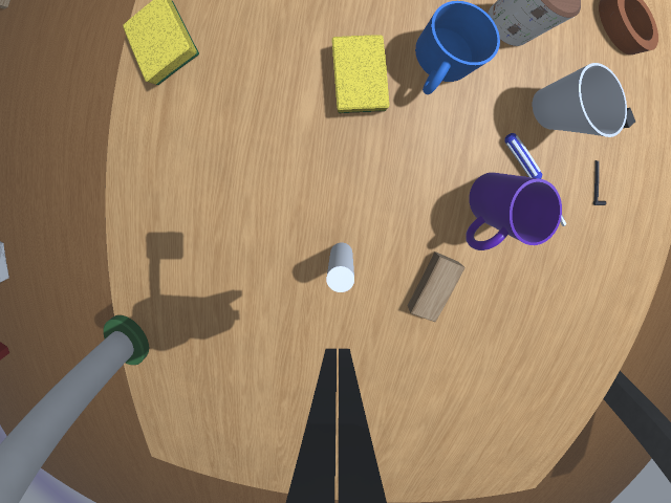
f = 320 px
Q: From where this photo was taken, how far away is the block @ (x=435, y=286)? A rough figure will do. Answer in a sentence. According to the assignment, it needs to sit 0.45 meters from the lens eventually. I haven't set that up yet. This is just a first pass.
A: It's about 0.37 meters away.
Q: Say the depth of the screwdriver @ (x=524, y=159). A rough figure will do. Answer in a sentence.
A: Its depth is about 0.33 meters.
